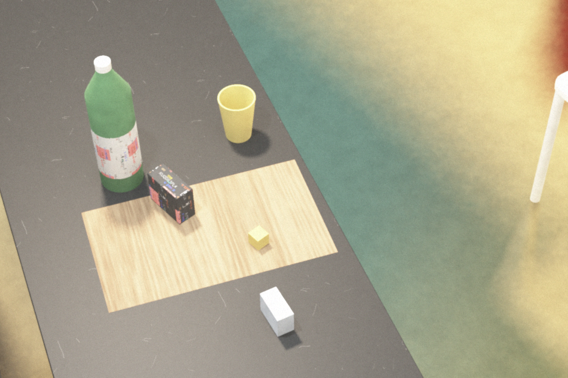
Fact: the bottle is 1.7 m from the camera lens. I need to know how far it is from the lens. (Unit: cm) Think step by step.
Depth = 170.0 cm (given)
There's nothing to calculate: the depth is 170.0 cm.
